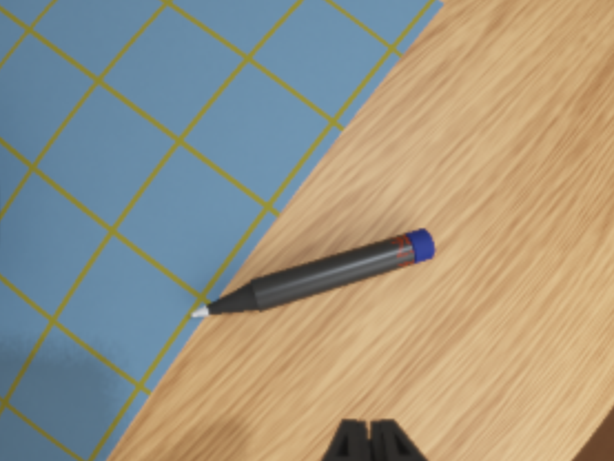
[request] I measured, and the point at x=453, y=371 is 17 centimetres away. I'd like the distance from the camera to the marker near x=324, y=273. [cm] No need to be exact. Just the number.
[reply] 15
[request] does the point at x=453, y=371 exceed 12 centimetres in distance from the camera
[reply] yes
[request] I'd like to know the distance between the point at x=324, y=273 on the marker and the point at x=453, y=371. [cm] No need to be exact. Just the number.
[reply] 6
